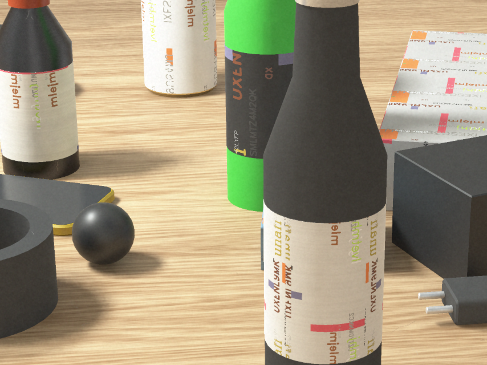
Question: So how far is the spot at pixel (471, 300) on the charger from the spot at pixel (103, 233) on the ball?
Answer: 23.3 centimeters

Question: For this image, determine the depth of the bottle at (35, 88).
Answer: 94.3 centimeters

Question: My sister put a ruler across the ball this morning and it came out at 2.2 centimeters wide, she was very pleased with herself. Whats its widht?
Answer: 2.2 centimeters

